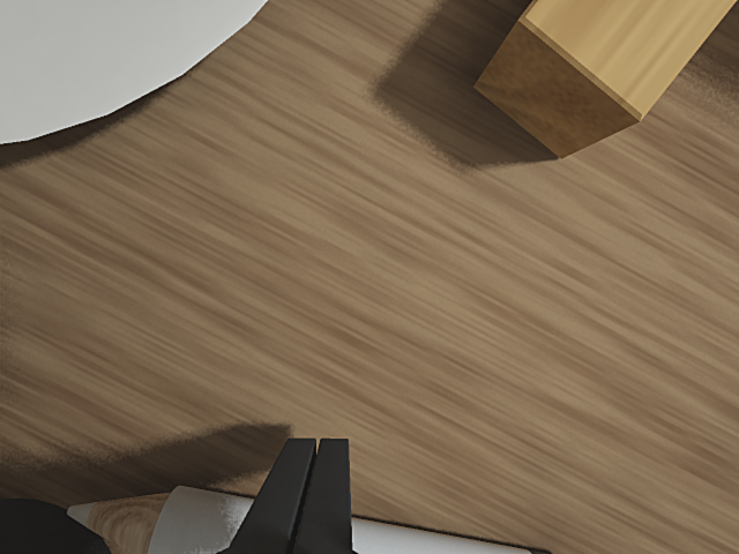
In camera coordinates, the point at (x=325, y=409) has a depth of 115 mm.
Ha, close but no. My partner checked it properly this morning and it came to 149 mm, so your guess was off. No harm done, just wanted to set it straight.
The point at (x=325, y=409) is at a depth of 149 mm.
